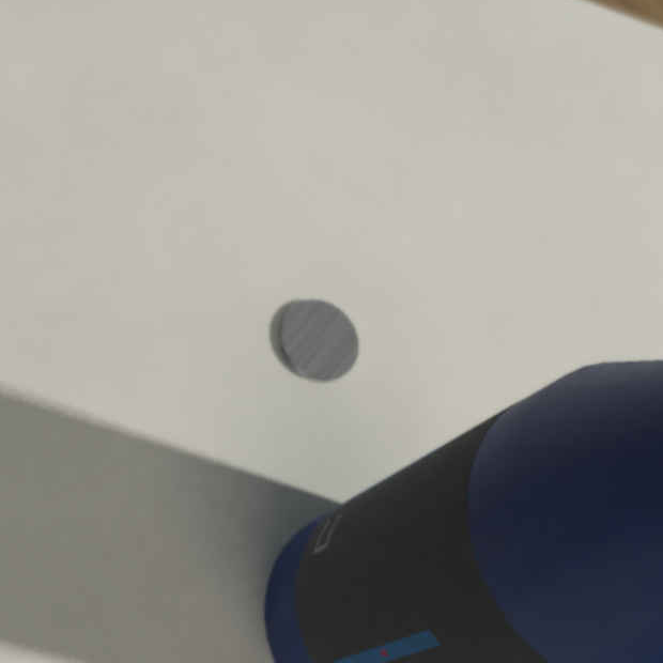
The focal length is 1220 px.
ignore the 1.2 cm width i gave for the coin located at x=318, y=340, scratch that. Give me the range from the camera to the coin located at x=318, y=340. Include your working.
Actual size ≈ 1.8 cm
Opposite edges: (288, 310), (349, 371)
Size in pixels = √((349 - 288)² + (371 - 310)²) = 86 px
Depth = focal length × actual size / size in pixels = 1220 × 1.8 / 86 = 25.5 cm
